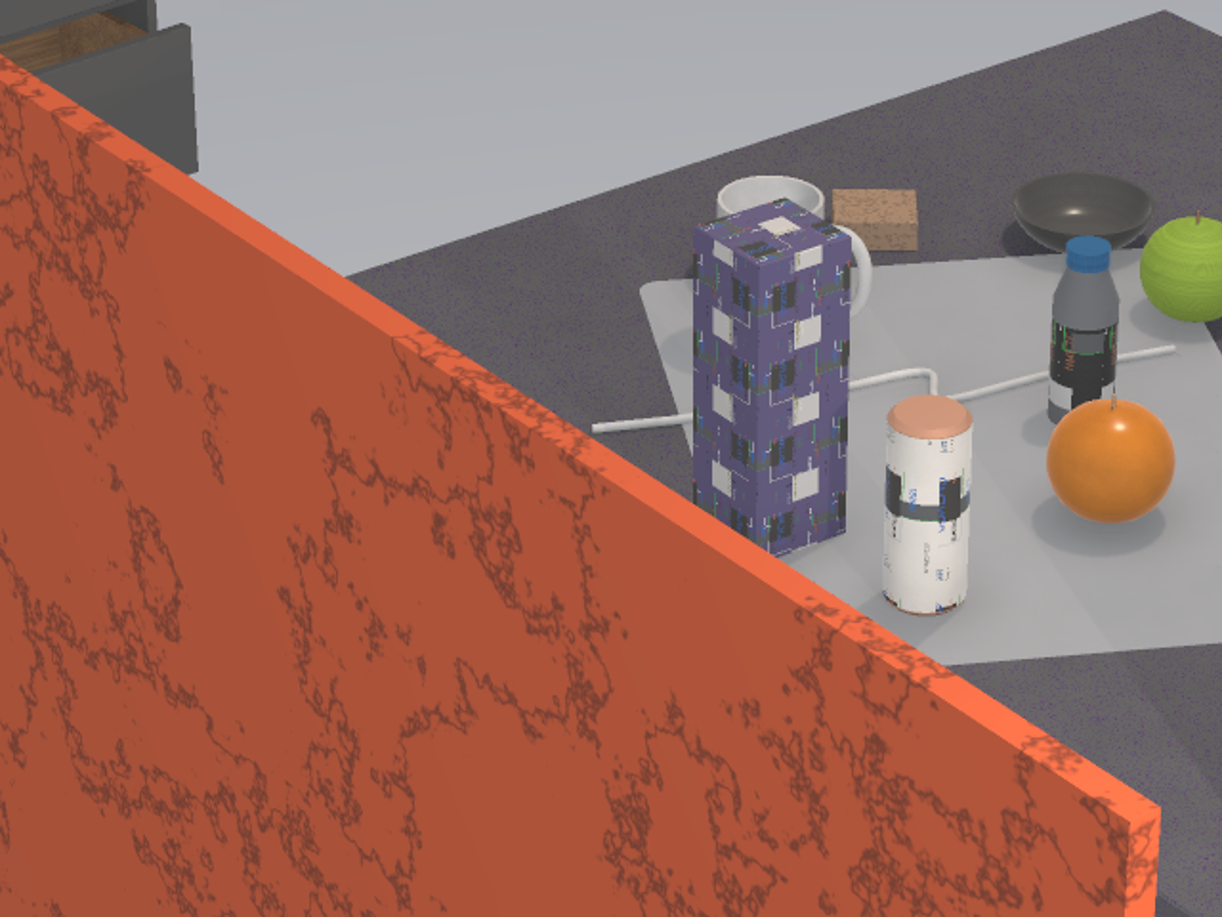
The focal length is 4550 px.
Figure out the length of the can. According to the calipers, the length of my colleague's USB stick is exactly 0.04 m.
Maybe 0.14 m.
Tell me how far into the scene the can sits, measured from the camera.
2.82 m or so.
